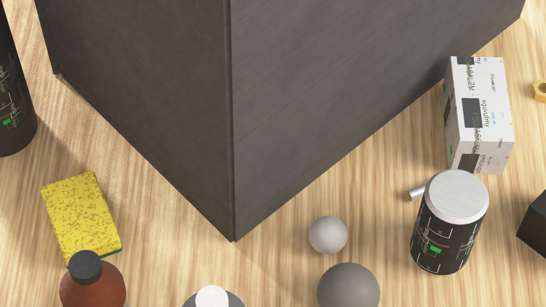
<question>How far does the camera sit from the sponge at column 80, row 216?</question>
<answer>Roughly 1099mm.</answer>
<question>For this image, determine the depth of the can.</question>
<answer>The depth is 1003mm.</answer>
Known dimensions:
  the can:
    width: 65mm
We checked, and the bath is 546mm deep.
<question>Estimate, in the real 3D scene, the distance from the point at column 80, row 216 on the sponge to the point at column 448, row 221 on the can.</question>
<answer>Straight line: 401mm.</answer>
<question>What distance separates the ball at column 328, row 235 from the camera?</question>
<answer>It's 1086mm away.</answer>
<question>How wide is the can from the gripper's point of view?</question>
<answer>65mm wide.</answer>
